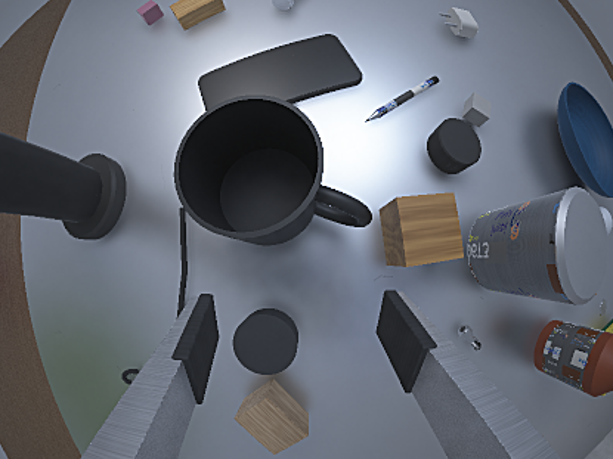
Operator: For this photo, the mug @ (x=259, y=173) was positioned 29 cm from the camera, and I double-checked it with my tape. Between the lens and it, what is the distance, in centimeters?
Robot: 29 cm
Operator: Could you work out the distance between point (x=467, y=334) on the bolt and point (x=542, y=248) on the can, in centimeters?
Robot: 14.6 cm
